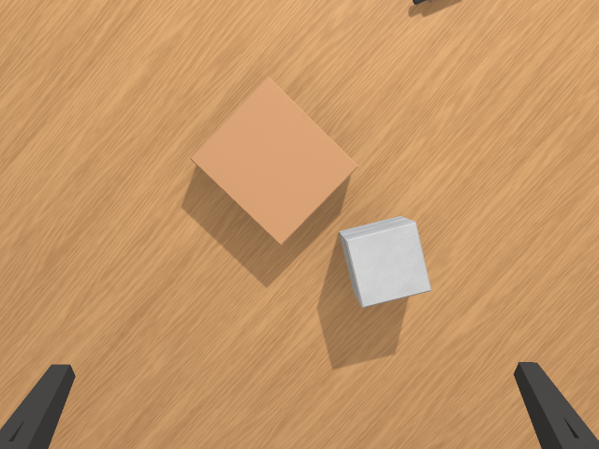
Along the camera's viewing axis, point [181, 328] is 0.363 m out.
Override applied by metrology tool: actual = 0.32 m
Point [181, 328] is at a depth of 0.32 m.
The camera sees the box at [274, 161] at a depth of 0.283 m.
